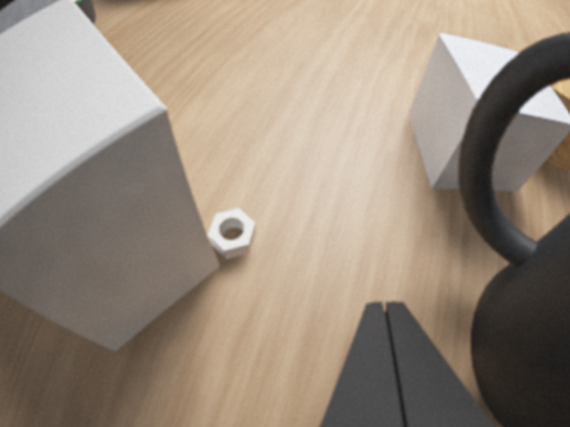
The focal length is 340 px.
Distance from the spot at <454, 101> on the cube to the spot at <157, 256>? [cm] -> 10 cm
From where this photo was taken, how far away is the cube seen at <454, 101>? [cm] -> 10 cm
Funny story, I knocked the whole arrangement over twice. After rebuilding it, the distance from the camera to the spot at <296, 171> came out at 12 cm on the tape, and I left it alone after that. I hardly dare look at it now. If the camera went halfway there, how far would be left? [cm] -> 6 cm
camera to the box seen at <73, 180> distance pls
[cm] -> 5 cm
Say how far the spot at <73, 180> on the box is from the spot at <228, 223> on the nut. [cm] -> 6 cm
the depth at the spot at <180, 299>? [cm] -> 10 cm
